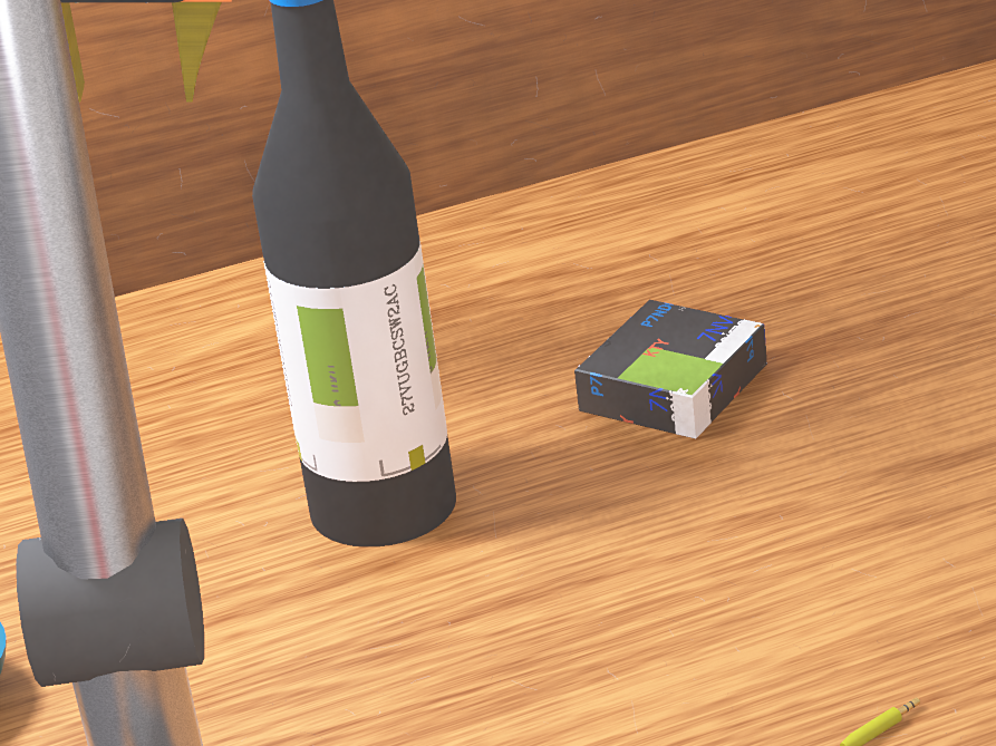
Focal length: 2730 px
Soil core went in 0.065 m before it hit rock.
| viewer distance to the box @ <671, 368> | 1.45 m. |
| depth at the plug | 1.22 m. |
